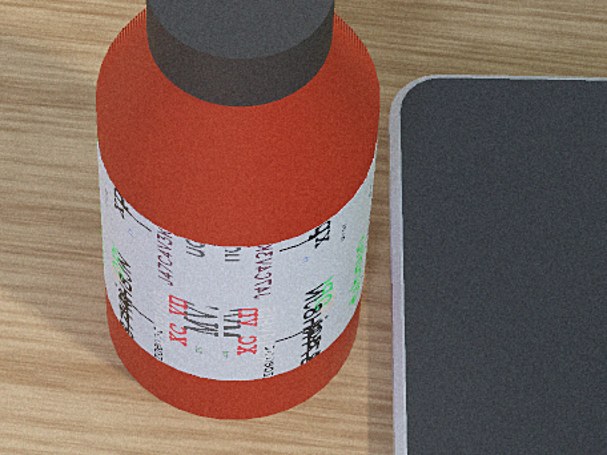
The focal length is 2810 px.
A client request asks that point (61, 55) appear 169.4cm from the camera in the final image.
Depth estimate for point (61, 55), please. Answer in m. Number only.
0.559
